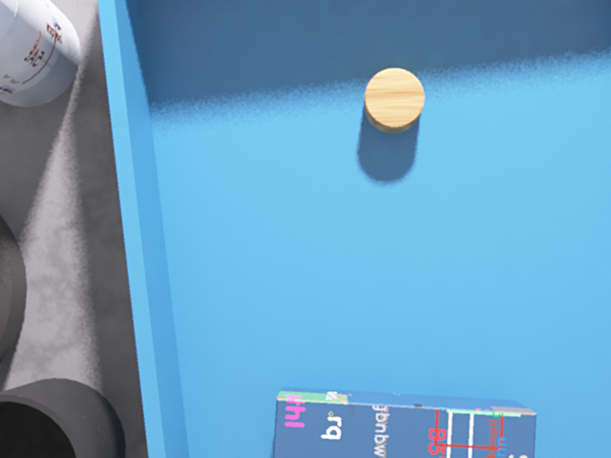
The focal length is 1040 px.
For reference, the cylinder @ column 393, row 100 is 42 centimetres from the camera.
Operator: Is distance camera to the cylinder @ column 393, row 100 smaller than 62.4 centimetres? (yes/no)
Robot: Yes
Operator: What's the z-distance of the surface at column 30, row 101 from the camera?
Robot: About 43.2 centimetres
